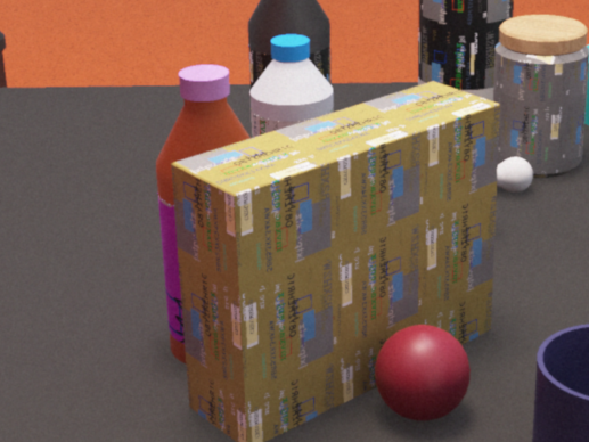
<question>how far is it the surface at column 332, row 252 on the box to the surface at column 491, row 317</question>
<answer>186 mm</answer>
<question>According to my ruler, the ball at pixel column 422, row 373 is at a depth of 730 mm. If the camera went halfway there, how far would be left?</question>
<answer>365 mm</answer>
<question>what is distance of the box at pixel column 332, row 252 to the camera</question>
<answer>732 mm</answer>
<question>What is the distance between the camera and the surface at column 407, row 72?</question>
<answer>3248 mm</answer>
